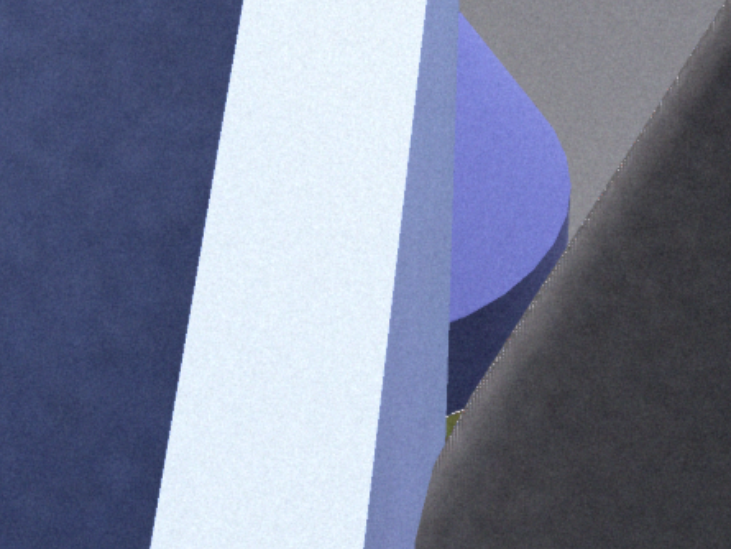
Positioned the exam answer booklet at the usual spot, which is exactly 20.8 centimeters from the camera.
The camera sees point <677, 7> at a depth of 222.6 centimeters.
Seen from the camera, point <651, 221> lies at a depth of 23.1 centimeters.
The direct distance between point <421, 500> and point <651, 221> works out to 13.8 centimeters.
